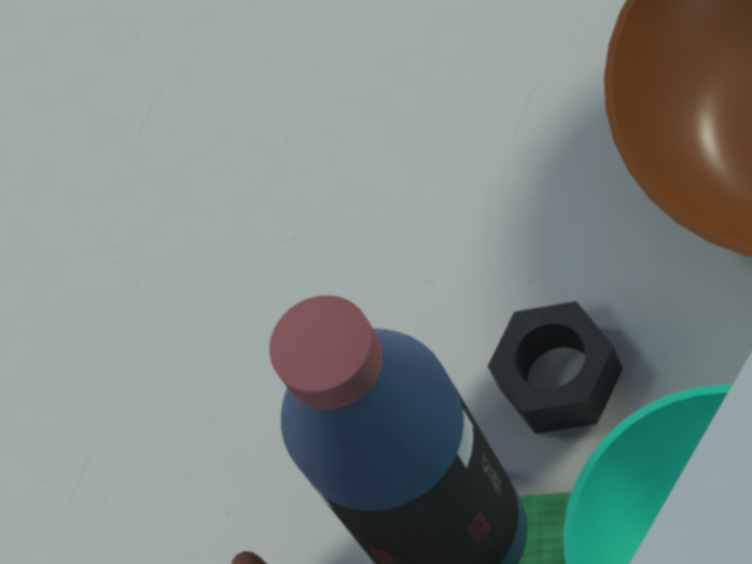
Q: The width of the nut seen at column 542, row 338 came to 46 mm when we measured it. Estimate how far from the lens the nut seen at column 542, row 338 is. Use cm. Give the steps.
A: Physical span = 4.6 cm (from the question)
Edges: (510, 403), (601, 331)
Apparent span = sqrt((601 - 510)^2 + (403 - 331)^2) = 116 px
Focal length ≈ 2350 px
Distance from the camera = focal length * physical span / apparent span = 2350 * 4.6 / 116 = 93.2 cm
